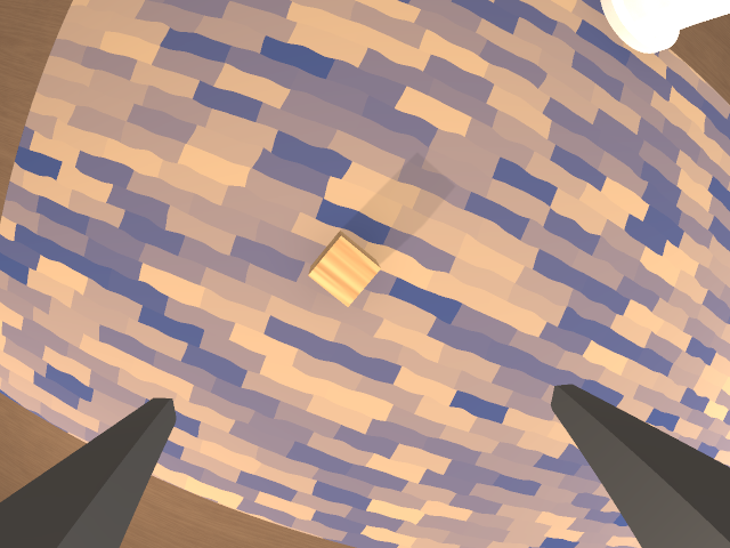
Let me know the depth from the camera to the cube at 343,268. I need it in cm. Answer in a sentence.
The camera is separated from the cube at 343,268 by 30.6 cm.

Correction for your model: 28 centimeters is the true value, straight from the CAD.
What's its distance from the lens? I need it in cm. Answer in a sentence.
The camera is separated from the cube at 343,268 by 28 cm.

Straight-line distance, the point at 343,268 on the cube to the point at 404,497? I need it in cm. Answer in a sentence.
Going straight from the point at 343,268 on the cube to the point at 404,497 covers 22.5 cm.

